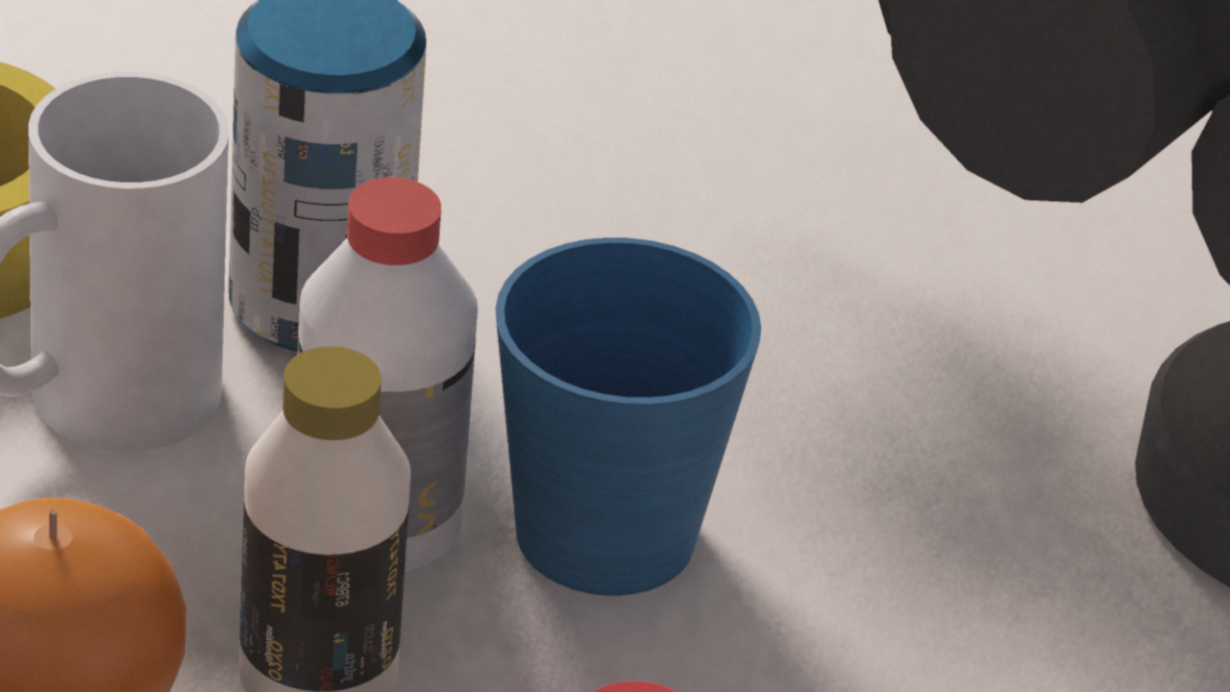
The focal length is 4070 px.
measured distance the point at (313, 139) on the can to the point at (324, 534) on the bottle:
0.19 metres
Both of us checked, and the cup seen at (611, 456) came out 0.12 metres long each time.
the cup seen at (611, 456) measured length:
0.12 metres
